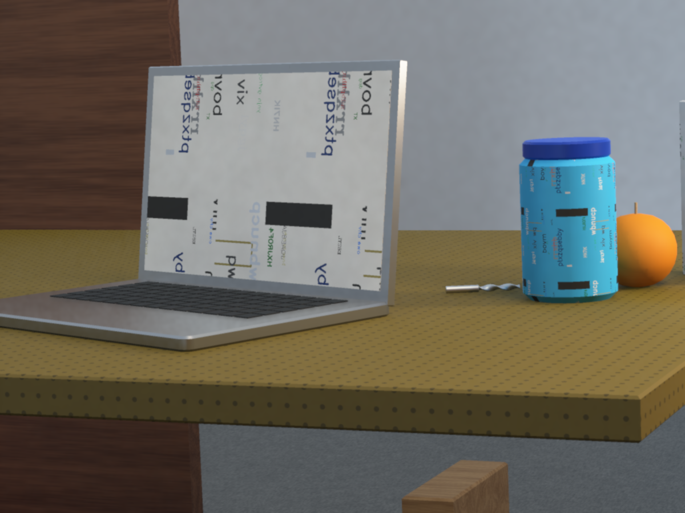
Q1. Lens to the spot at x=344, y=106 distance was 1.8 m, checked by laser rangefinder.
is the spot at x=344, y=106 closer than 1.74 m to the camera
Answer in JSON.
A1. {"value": false}

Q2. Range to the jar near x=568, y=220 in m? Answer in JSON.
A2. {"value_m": 1.78}

